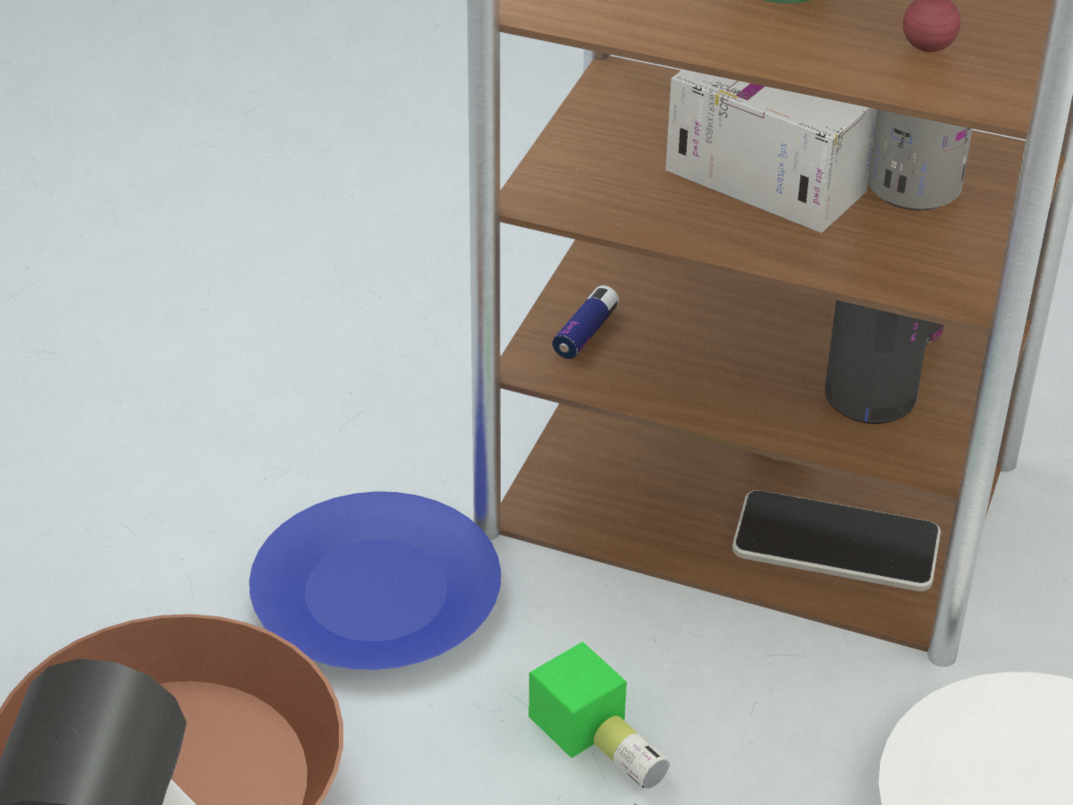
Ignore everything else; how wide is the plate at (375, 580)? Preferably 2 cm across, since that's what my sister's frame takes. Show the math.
Depth ~ 154.3 cm
Edges: (249, 592), (500, 569)
Apparent size = sqrt((500 - 249)**2 + (592 - 569)**2) = 252 px
Focal length ~ 2070 px
True size = depth * apparent size / focal length = 154.3 * 252 / 2070 = 18.8 cm
